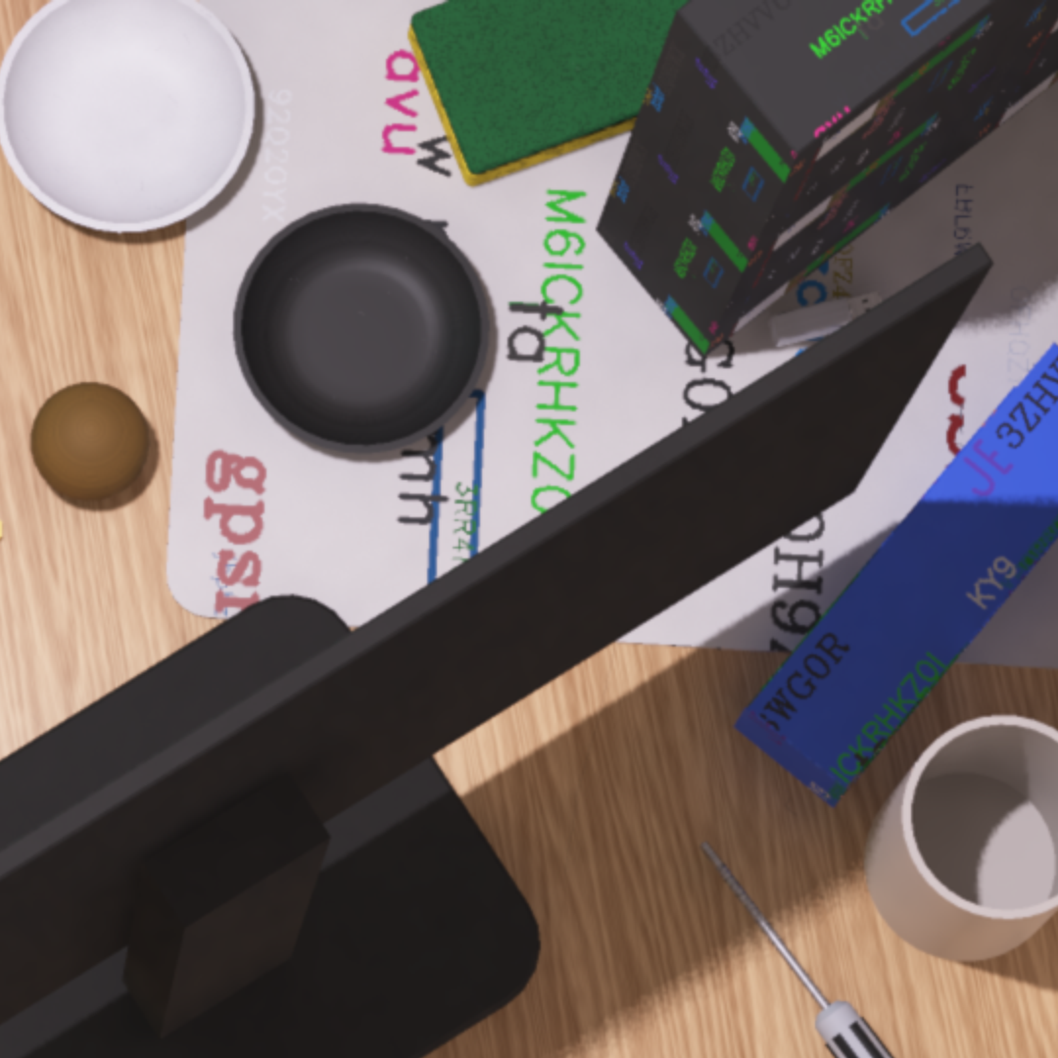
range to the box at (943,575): 2.56 meters
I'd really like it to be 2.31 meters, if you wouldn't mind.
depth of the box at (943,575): 2.56 meters
